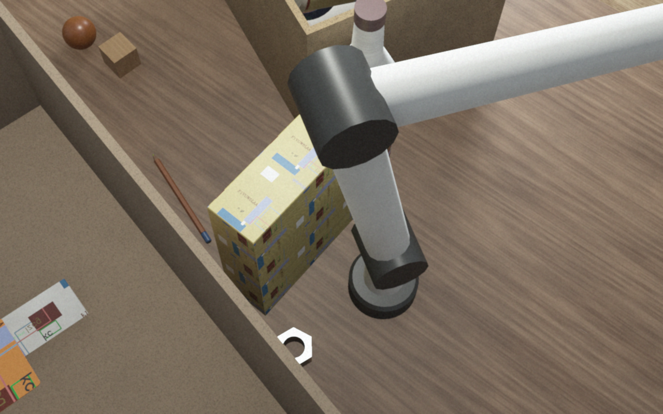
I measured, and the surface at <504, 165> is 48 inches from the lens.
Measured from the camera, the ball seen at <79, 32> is 49.4 inches away.
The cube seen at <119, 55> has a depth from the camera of 49 inches.
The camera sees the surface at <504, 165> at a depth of 48 inches.
